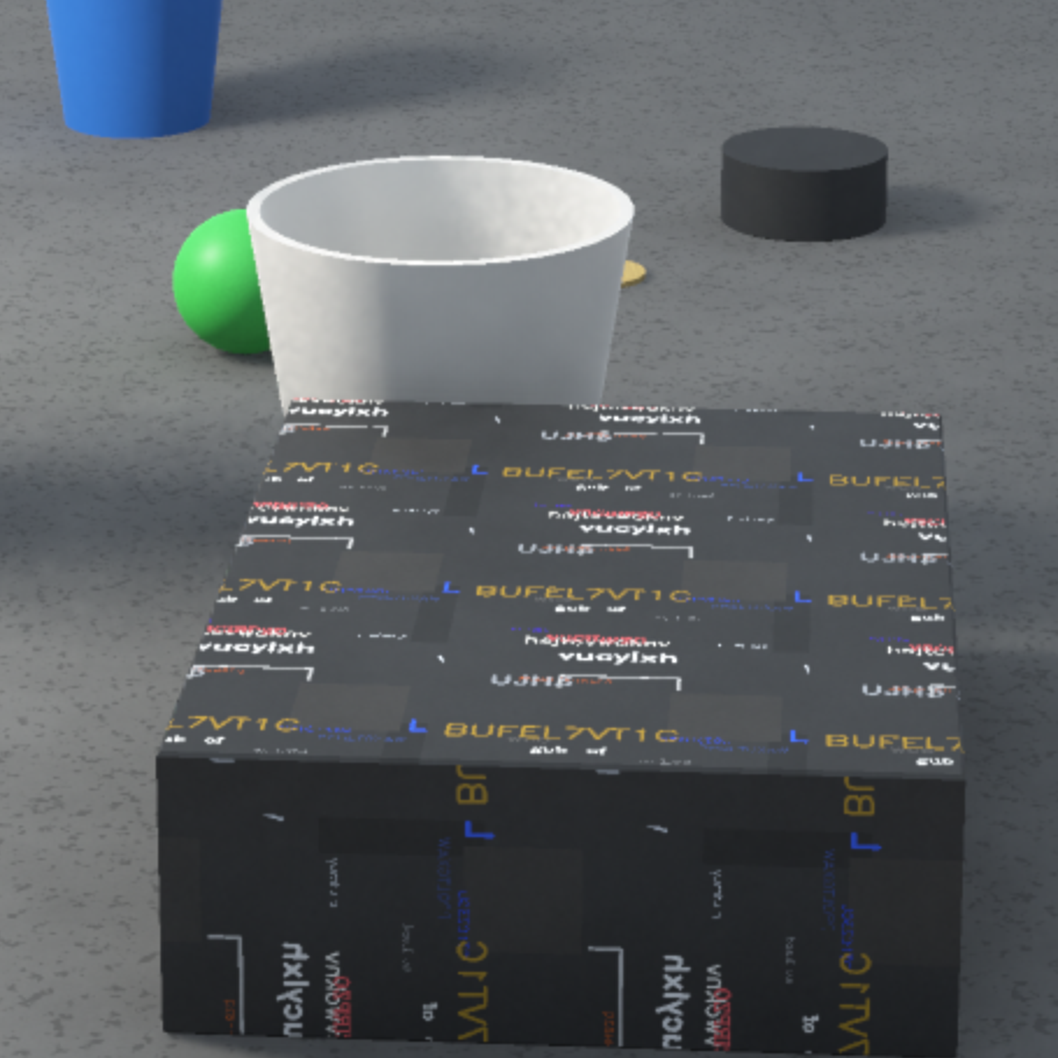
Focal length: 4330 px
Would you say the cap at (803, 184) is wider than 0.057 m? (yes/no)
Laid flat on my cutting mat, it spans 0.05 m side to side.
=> No.
